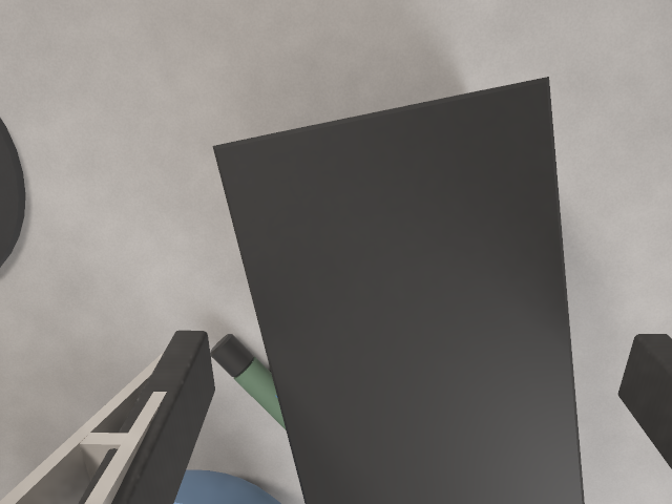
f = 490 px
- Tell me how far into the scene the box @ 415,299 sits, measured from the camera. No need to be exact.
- 10cm
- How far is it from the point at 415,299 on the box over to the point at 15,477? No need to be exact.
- 22cm
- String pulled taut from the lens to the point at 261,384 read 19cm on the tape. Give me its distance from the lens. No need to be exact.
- 19cm
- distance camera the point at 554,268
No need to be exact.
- 10cm
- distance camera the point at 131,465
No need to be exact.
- 7cm
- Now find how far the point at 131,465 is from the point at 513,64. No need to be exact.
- 16cm
